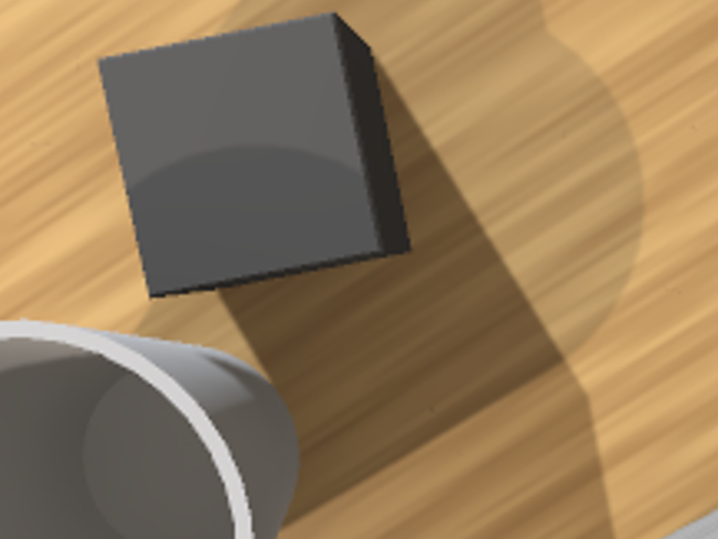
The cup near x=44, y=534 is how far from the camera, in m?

I'd estimate 0.289 meters.

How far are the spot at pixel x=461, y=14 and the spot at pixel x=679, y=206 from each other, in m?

Approximately 0.07 meters.

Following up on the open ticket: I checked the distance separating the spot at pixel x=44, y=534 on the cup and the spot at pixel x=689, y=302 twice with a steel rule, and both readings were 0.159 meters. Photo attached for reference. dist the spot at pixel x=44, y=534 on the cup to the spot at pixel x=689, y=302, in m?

From what you told me, 0.159 meters.

